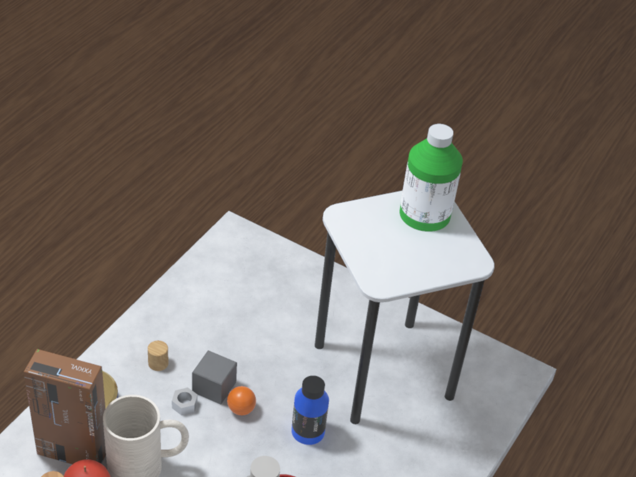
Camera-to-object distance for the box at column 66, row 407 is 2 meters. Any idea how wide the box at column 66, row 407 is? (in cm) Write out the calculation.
Depth: about 200.0 cm, as given
Edge pixels: (29, 407), (105, 405)
Size in the image = sqrt((105 - 29)^2 + (407 - 405)^2) = 76 px
Focal length: about 1170 px
Real size = depth * size in the image / focal length = 200.0 * 76 / 1170 = 13.0 cm
